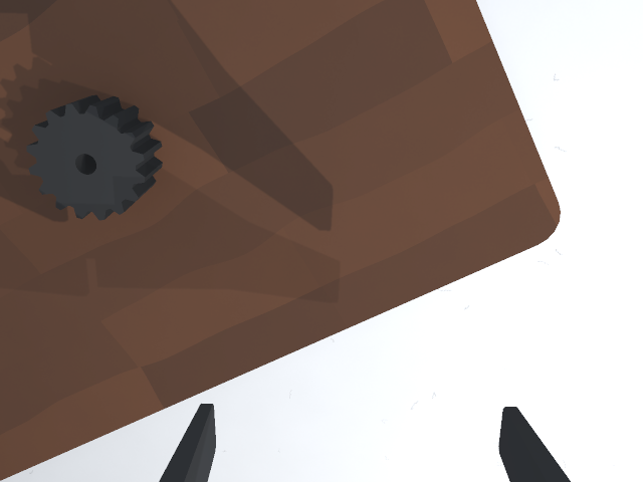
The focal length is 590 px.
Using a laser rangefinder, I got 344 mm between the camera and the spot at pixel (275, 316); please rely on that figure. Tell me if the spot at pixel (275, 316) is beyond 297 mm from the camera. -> Yes
